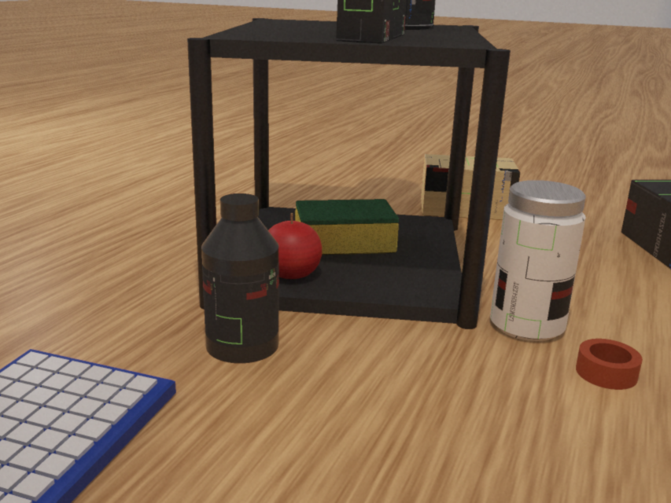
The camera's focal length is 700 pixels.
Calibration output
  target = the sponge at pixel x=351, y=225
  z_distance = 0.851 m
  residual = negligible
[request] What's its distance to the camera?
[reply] 0.851 m.
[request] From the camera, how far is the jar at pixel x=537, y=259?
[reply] 0.672 m.
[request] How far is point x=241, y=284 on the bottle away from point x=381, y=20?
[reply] 0.277 m.
